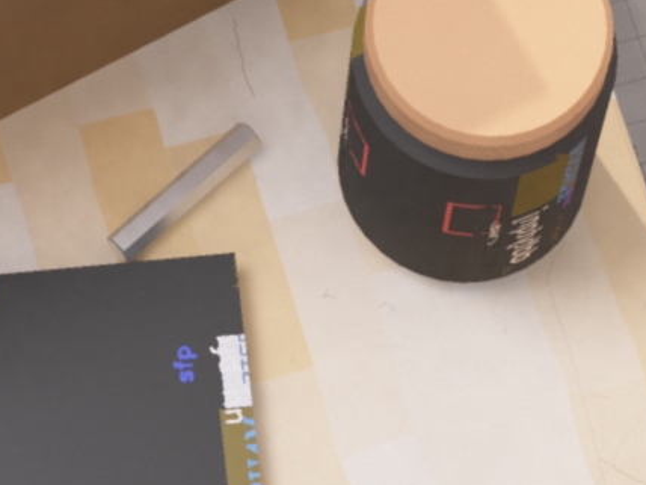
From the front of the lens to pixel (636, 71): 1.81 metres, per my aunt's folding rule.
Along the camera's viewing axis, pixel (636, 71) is 1.81 metres out.
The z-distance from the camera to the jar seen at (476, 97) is 1.02 metres.
